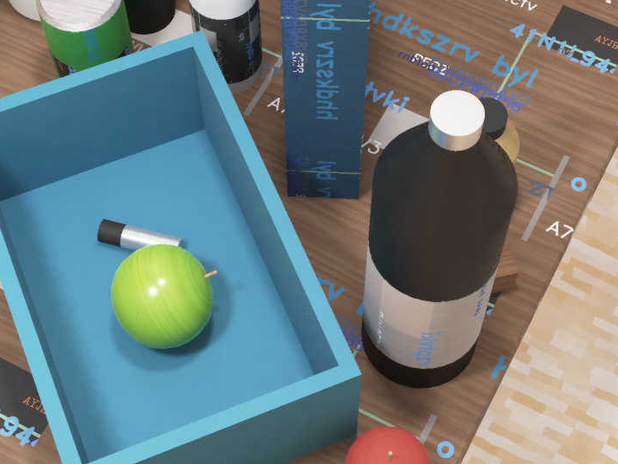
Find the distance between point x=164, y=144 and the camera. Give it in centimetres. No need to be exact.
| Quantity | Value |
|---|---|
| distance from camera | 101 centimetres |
101 centimetres
